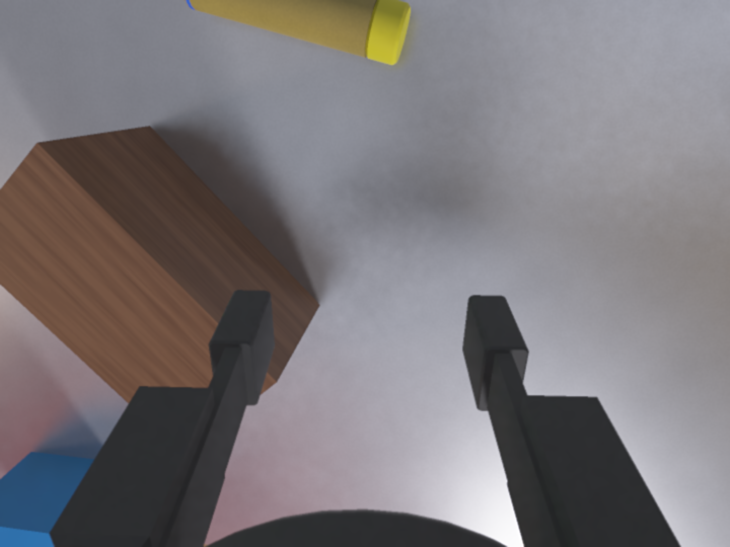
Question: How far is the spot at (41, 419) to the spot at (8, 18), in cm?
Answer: Straight line: 18 cm.

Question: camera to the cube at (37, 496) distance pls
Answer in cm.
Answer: Roughly 24.1 cm from the viewpoint.

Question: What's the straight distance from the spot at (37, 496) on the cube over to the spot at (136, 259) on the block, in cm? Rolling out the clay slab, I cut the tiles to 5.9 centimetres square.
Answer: I get 15.8 cm.

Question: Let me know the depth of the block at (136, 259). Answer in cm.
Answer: Around 15.6 cm.

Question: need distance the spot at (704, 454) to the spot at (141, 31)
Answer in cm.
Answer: About 27.3 cm, straight-line.

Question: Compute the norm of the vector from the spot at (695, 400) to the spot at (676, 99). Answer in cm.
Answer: Close to 11.6 cm.

